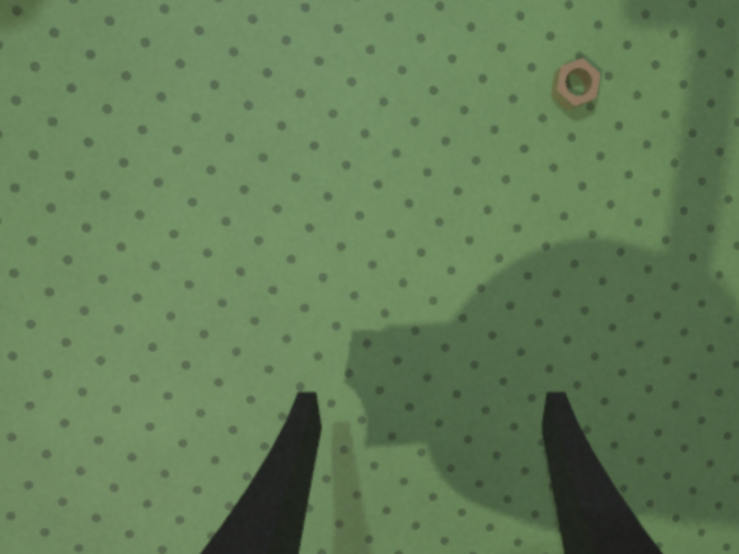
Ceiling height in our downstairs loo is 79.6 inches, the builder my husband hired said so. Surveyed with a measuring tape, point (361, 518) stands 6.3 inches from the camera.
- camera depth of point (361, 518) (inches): 6.3
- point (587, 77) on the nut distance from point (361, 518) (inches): 5.5
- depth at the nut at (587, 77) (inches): 5.7
